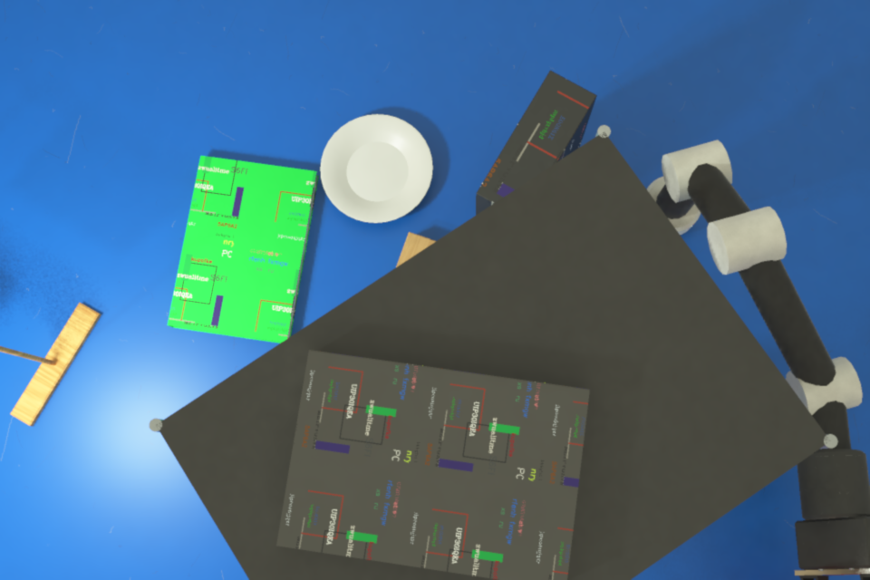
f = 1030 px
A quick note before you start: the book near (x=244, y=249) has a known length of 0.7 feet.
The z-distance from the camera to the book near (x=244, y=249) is 4.1 feet.
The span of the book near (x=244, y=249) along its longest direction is 0.7 feet.
